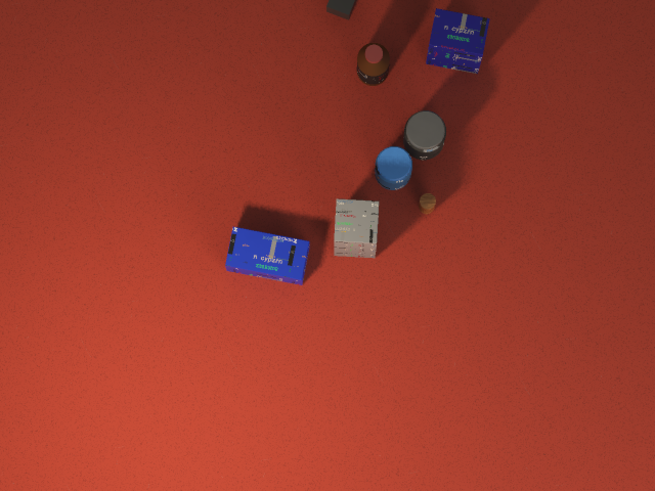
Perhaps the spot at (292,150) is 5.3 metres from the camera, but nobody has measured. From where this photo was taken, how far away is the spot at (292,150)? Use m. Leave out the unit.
4.73

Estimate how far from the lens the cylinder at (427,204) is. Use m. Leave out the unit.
4.66

